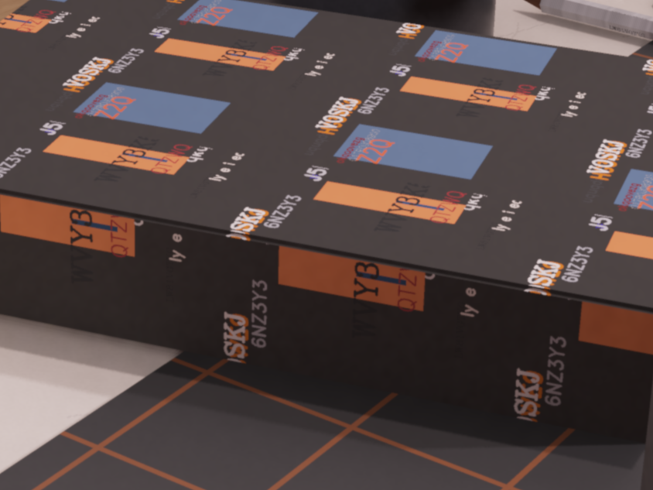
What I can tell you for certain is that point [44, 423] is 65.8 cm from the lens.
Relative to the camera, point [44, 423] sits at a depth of 65.8 cm.
